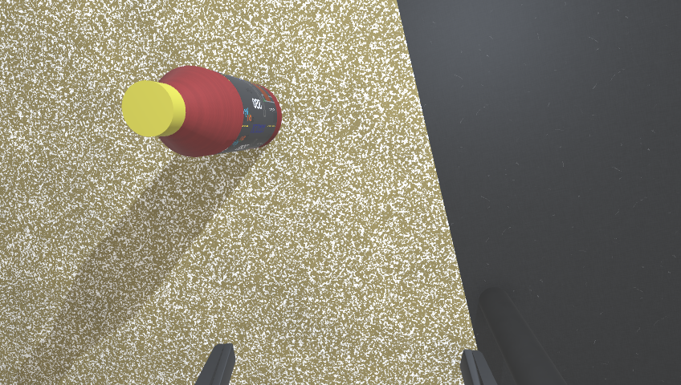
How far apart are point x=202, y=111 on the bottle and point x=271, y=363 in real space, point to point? ~0.279 meters.
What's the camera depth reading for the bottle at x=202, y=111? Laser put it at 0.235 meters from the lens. 0.235 meters.
